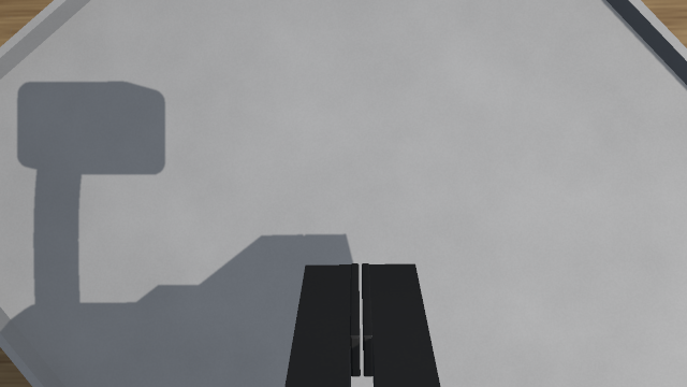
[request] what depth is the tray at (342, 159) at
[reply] 181 mm
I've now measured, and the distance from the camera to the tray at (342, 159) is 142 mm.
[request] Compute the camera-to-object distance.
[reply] 142 mm
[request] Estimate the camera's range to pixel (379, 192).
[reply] 141 mm
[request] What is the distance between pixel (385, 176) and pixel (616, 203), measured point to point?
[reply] 70 mm
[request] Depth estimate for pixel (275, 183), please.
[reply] 142 mm
